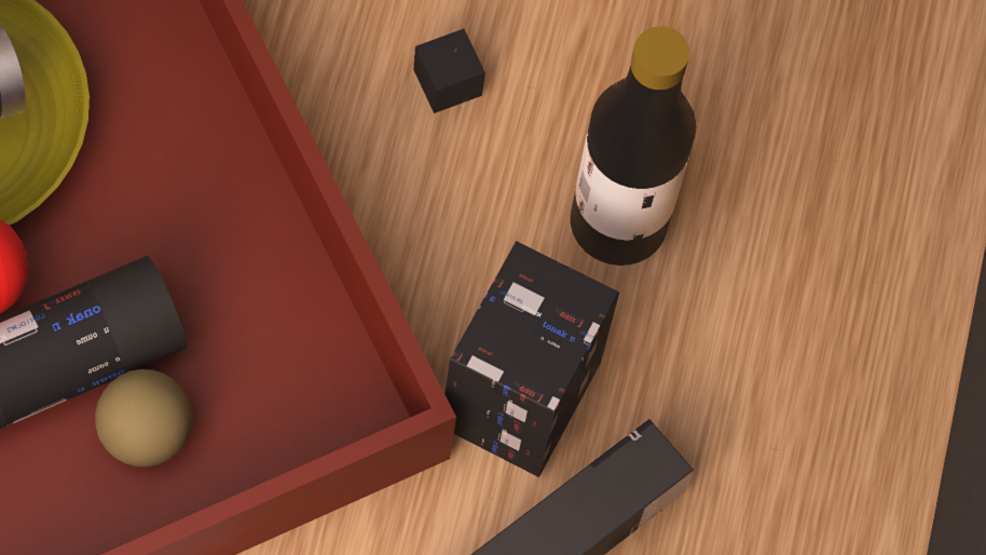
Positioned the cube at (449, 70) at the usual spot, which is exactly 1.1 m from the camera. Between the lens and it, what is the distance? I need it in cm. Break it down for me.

Distance from the camera: about 110.0 cm, as given
There's nothing to calculate: the depth is 110.0 cm.
